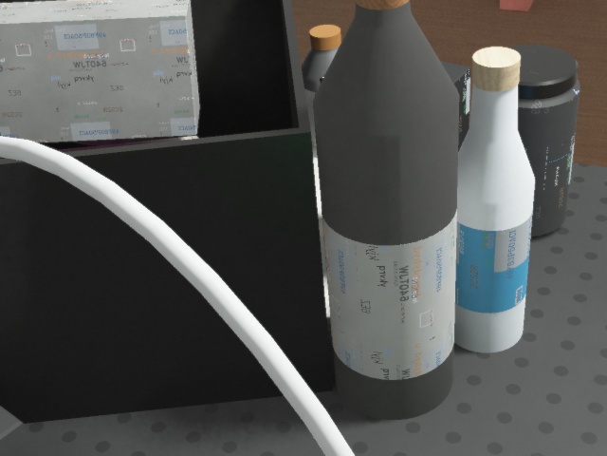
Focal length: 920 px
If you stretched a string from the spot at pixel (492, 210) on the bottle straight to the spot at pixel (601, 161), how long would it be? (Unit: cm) 203.9 centimetres.
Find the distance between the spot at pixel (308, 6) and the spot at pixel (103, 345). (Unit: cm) 310.5 centimetres.
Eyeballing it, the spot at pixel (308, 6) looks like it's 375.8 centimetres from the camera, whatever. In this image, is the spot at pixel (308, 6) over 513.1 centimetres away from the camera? No.
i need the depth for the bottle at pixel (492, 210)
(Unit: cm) 62.3 centimetres.
